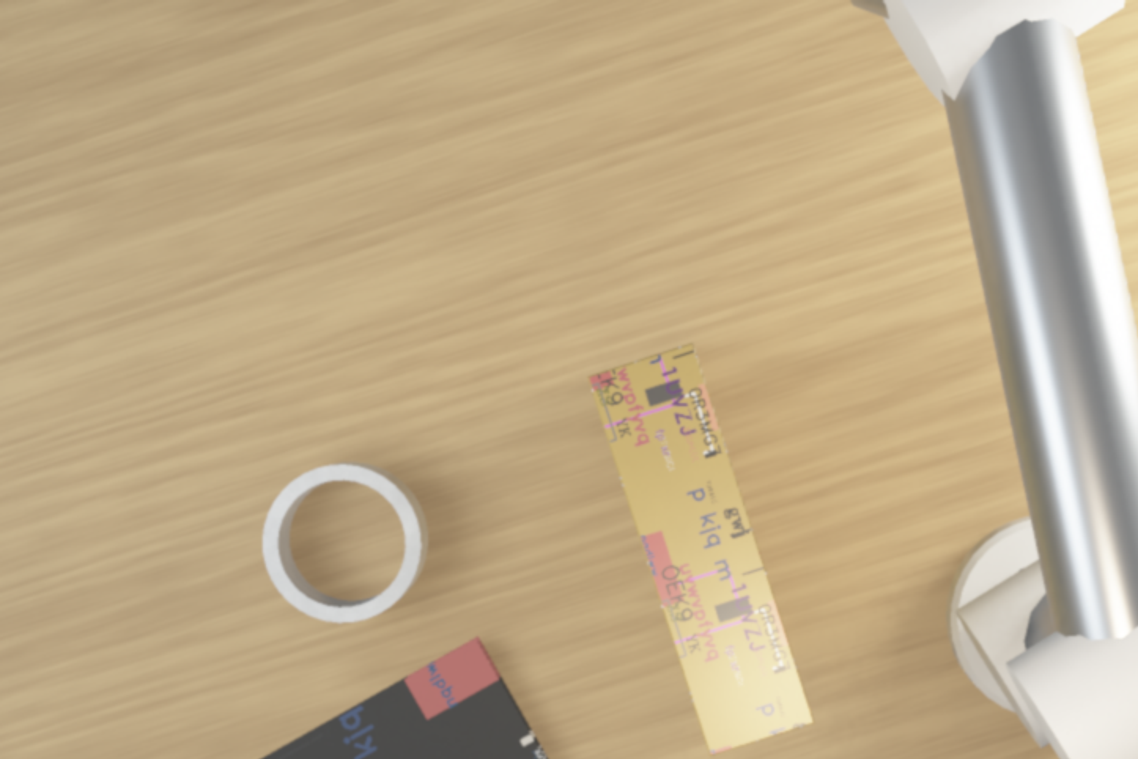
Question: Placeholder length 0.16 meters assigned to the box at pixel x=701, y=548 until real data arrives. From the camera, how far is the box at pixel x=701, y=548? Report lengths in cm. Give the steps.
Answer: Real size: about 20.0 cm
Edges: (640, 359), (761, 738)
Size in pixels = sqrt((761 - 640)^2 + (738 - 359)^2) = 398 px
Focal length: about 2670 px
Distance from the camera = focal length * real size / size in pixels = 2670 * 20.0 / 398 = 134.2 cm
